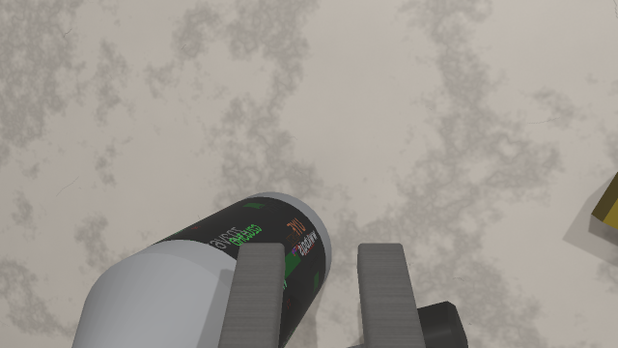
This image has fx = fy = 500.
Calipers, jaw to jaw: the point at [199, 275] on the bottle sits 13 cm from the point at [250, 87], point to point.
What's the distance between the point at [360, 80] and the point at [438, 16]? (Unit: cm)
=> I get 4.6 cm.
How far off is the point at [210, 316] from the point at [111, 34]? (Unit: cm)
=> I get 19 cm.
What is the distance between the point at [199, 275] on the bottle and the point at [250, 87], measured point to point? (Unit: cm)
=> 13 cm
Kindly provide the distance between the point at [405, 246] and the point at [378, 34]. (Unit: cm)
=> It comes to 10.4 cm.
